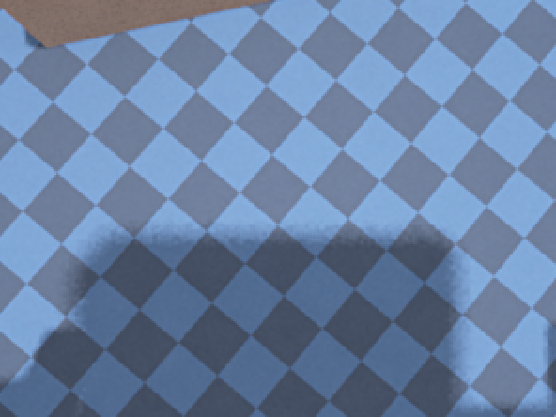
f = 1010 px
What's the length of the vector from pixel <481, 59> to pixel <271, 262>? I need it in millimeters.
74 mm

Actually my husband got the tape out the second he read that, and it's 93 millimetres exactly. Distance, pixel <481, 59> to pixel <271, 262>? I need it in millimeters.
93 mm

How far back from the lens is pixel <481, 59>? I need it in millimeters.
318 mm

